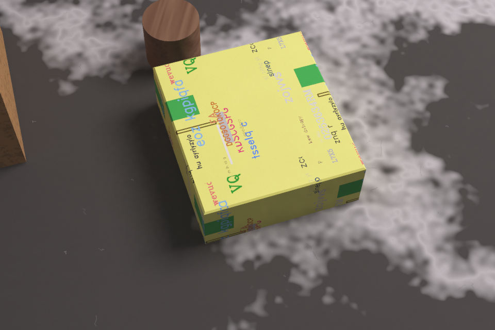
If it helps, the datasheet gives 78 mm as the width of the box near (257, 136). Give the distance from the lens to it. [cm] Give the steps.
Physical span = 7.8 cm (your figure)
Edges: (176, 156), (338, 110)
Span in pixels = √((338 - 176)² + (156 - 110)²) = 168 px
Focal length ≈ 860 px
Distance from the camera = focal length × physical span / span in pixels = 860 × 7.8 / 168 = 39.9 cm
